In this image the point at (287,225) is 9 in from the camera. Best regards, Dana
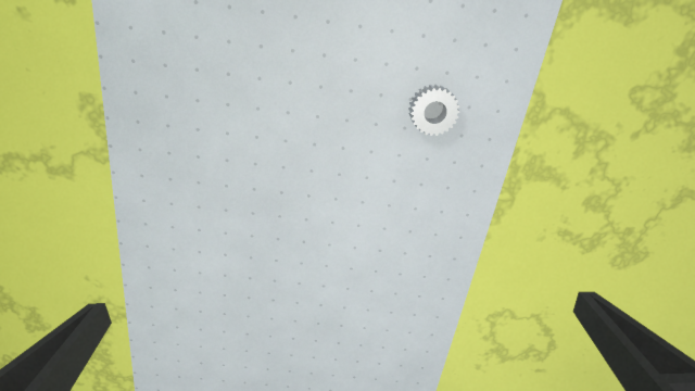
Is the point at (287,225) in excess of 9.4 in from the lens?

No.

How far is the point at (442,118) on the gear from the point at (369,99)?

1.4 in.

